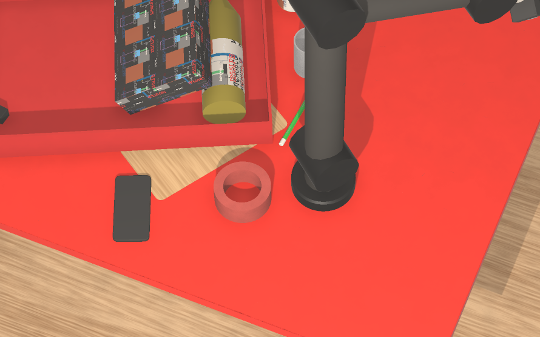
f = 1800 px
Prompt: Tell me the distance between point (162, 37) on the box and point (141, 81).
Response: 10 cm

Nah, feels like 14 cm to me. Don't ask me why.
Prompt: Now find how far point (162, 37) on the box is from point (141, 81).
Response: 10 cm

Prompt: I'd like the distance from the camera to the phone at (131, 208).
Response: 357 cm

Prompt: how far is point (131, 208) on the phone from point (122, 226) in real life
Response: 4 cm

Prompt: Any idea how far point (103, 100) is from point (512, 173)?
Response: 85 cm

